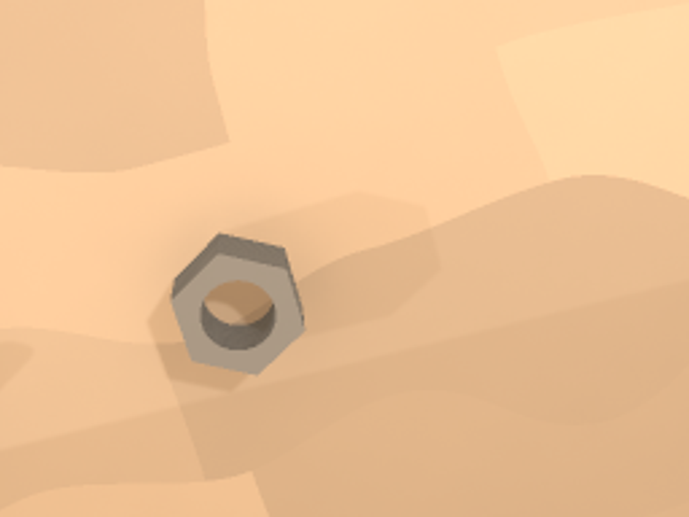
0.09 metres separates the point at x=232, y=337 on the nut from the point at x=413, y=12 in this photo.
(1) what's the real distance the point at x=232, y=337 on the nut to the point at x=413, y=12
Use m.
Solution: It comes to 0.09 m.
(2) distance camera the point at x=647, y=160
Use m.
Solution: Depth: 0.274 m.
